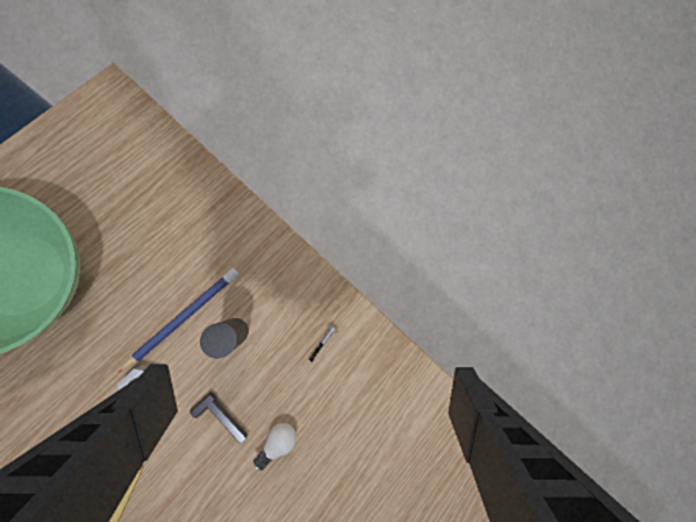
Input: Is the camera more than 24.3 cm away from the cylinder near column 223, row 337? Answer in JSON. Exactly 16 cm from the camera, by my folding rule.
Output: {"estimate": false}
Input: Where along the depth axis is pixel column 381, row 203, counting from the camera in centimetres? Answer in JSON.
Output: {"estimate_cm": 90.6}
